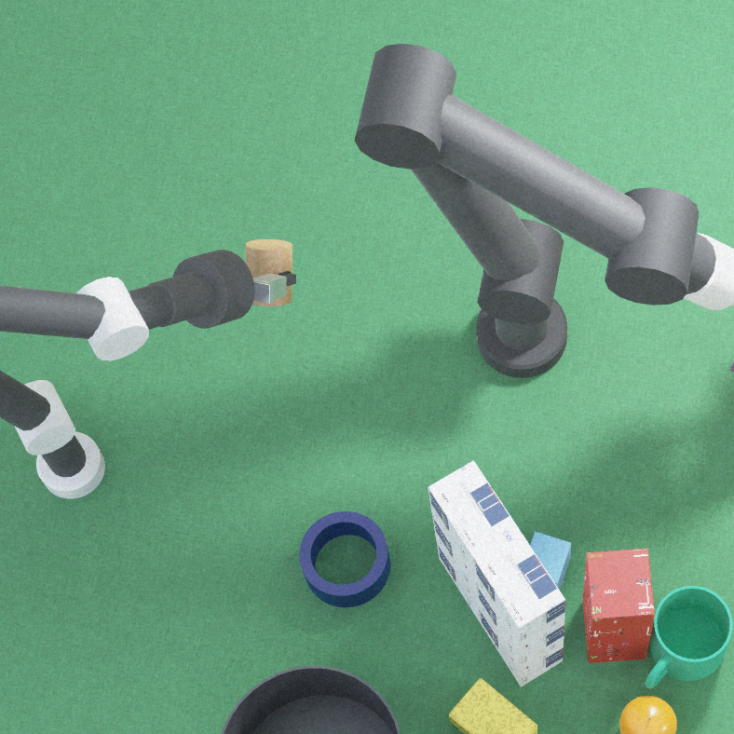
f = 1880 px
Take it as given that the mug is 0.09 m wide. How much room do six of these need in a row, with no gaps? 0.54 m
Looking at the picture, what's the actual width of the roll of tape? 0.1 m
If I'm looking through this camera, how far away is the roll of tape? 2.25 m
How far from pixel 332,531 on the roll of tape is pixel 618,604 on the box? 0.4 m
